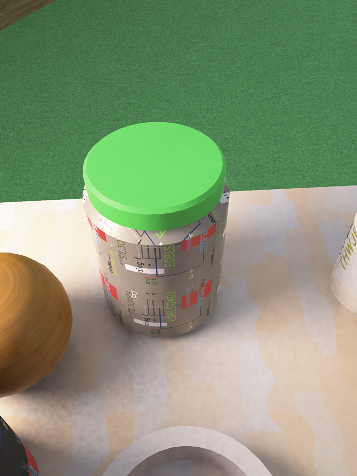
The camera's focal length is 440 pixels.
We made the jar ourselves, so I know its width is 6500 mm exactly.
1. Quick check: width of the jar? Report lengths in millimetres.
About 73 mm, going by the photo. Is 6500 mm a typo?
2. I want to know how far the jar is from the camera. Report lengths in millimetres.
207 mm
